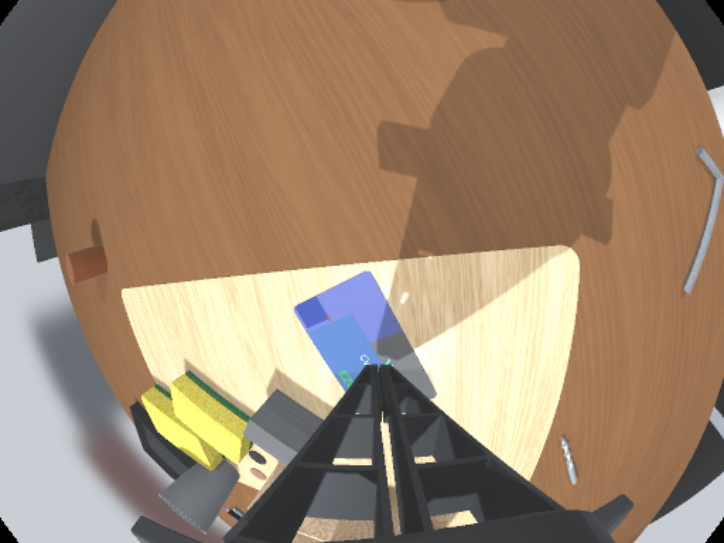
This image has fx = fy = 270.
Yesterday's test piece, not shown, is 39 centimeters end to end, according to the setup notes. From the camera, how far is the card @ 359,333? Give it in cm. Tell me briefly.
Roughly 14.7 centimeters from the viewpoint.
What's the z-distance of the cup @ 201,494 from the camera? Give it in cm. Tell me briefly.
Around 19.8 centimeters.
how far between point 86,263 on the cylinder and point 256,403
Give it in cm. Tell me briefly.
Estimated: 26.3 centimeters.
